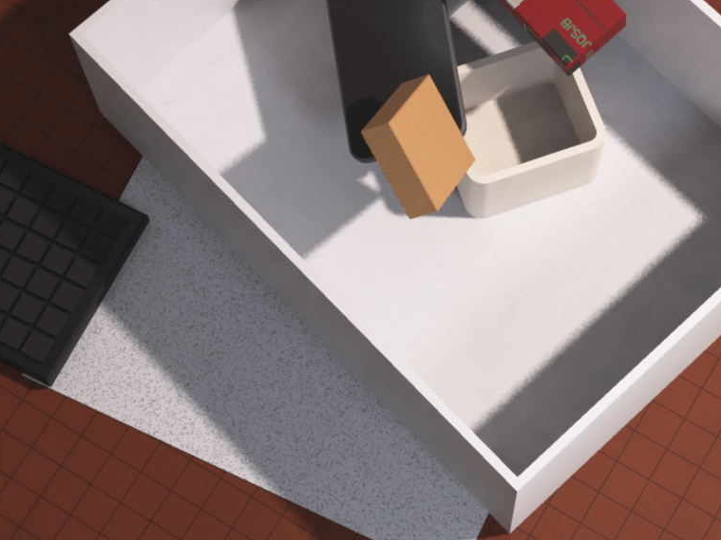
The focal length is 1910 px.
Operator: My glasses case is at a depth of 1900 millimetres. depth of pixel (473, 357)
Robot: ~1234 millimetres
